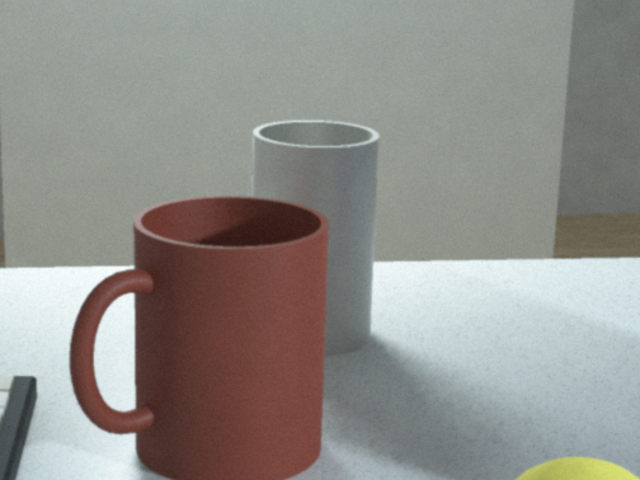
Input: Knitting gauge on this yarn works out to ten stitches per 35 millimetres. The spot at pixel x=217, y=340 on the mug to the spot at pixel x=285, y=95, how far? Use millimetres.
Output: 1507 millimetres
